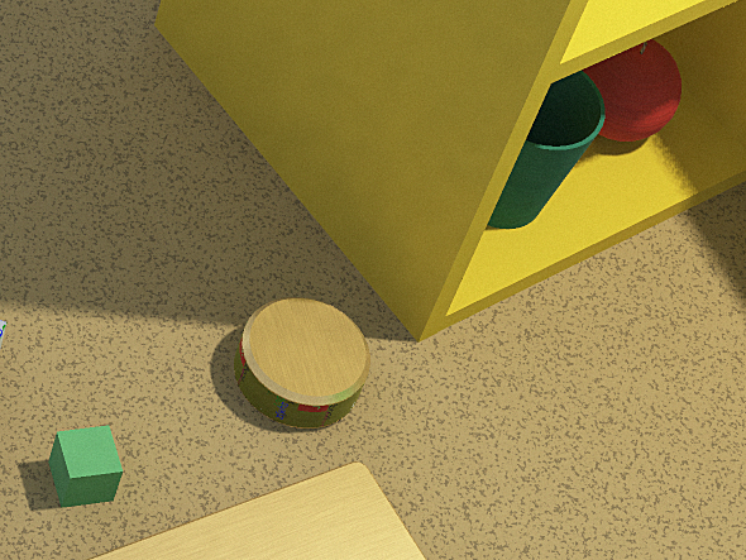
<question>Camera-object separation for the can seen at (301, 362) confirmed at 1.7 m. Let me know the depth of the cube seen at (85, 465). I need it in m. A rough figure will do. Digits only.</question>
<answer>1.6</answer>
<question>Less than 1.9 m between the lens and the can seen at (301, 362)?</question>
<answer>Yes.</answer>
